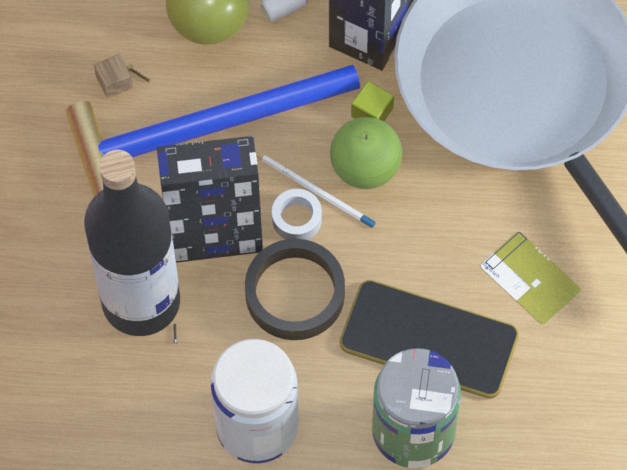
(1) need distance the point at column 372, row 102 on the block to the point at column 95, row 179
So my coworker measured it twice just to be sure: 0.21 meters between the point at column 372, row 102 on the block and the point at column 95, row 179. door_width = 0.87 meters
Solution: 0.21 meters
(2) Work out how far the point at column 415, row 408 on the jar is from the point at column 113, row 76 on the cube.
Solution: 0.36 meters
